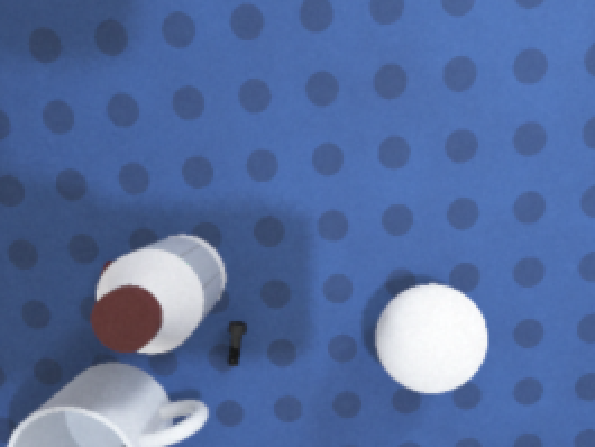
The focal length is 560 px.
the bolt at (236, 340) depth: 37 cm
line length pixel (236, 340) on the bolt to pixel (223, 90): 16 cm
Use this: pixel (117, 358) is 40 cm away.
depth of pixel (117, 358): 40 cm
